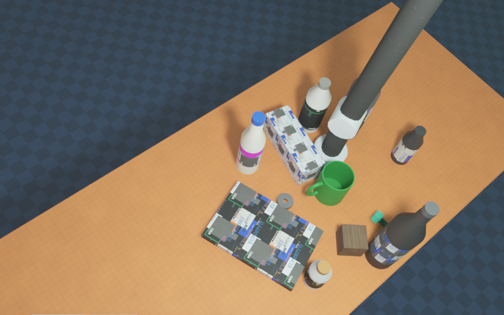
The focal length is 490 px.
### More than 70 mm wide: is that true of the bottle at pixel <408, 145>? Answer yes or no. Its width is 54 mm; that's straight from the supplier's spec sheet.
No.

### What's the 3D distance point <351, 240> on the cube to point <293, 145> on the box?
300 mm.

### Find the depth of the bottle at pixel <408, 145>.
1370 mm.

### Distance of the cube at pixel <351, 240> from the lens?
1257 mm.

